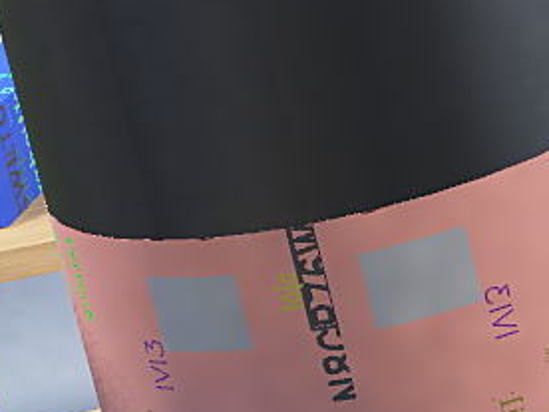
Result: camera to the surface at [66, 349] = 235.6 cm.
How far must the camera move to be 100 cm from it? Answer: 135.6 cm
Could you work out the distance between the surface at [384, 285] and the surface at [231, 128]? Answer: about 3.9 cm
